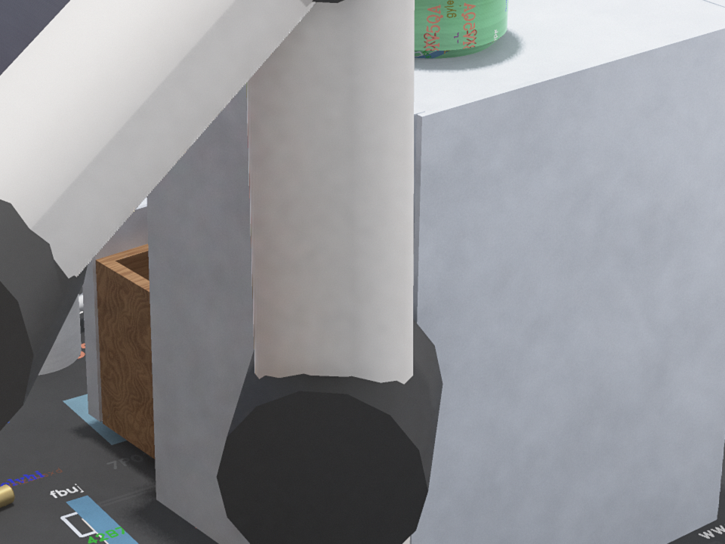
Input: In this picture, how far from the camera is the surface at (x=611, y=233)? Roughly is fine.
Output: Approximately 108 centimetres.
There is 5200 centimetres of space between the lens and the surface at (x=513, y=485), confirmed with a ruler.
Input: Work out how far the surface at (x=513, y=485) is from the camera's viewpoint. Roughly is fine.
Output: About 110 centimetres, going by the photo. Is 5200 centimetres a typo?
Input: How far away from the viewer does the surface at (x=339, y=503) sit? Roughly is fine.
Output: Roughly 93 centimetres from the viewpoint.
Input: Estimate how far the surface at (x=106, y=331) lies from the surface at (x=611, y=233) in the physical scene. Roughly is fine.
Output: Roughly 33 centimetres in a straight line.
